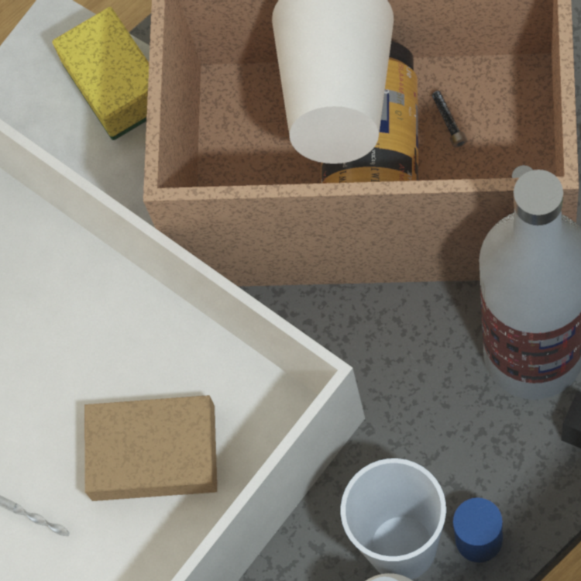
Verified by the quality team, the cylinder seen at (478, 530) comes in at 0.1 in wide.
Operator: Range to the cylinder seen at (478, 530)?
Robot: 4.5 feet
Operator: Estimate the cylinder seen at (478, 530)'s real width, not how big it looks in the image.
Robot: 0.1 in can't be right. It looks like about 0.1 feet.
